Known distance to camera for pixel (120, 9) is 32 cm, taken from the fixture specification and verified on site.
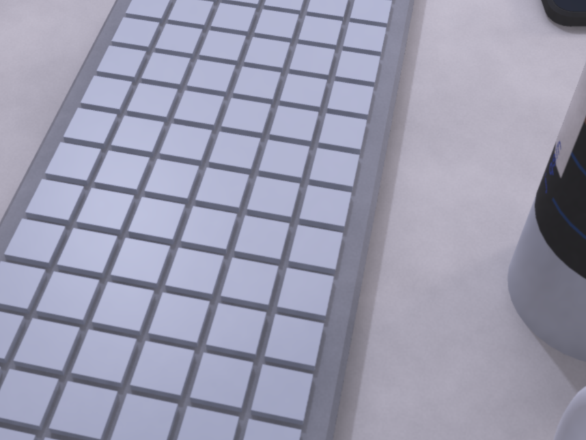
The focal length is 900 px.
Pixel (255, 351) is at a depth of 23.1 cm.
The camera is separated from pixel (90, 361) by 22.7 cm.
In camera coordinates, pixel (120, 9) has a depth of 32 cm.
